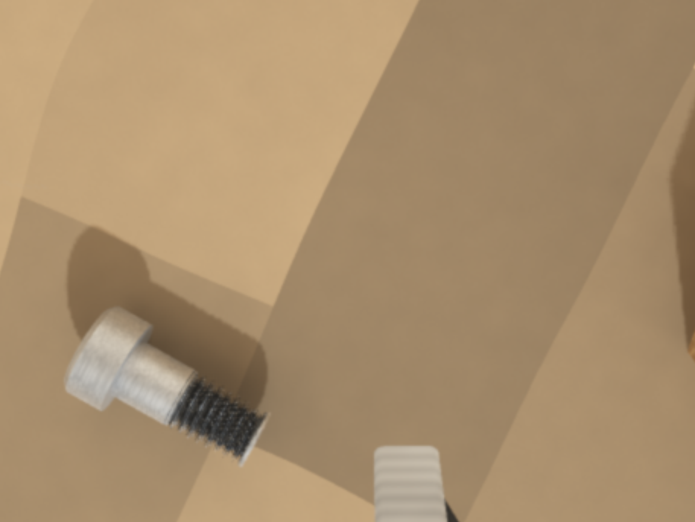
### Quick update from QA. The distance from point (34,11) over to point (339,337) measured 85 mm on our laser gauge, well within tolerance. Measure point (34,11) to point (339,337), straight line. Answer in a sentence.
The straight-line distance between point (34,11) and point (339,337) is 85 mm.

